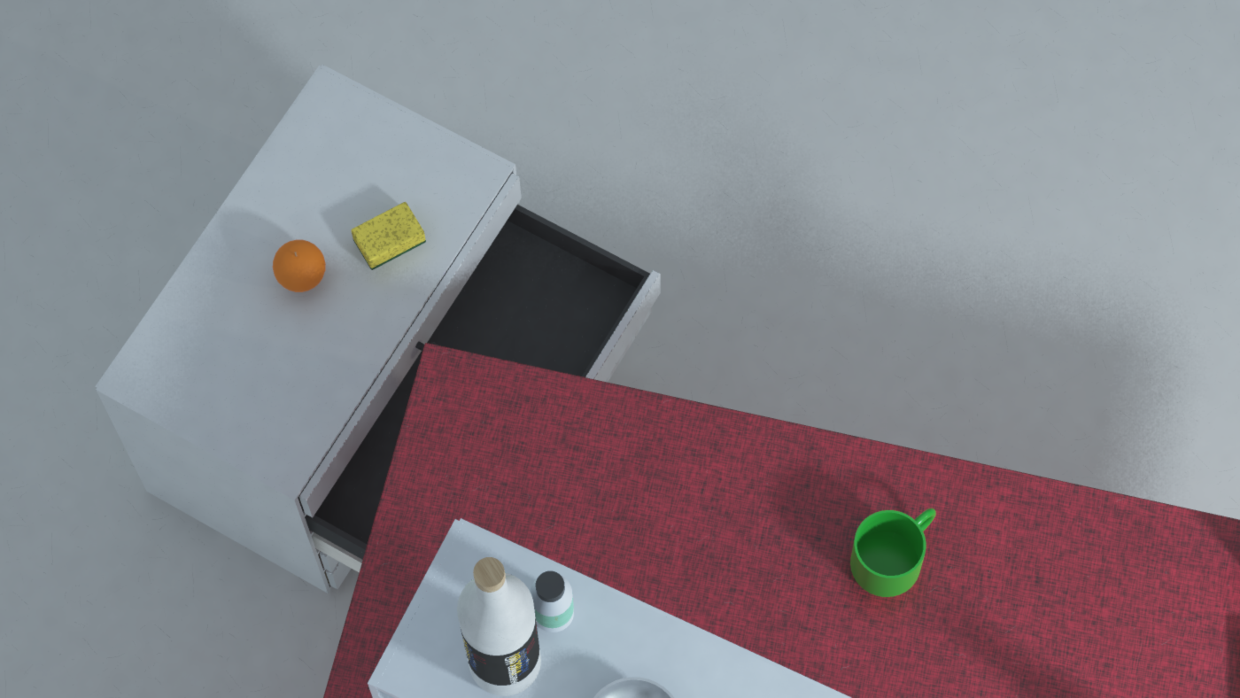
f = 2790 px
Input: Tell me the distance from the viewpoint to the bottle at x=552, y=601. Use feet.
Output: ~9.4 ft
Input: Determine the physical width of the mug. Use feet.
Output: ~0.3 ft
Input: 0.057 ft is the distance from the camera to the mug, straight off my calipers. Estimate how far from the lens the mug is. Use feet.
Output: About 11.4 ft, going by the photo. Is 0.057 ft a typo?
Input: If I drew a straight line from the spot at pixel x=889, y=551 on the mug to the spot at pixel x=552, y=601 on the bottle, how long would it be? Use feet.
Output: ~2.4 ft
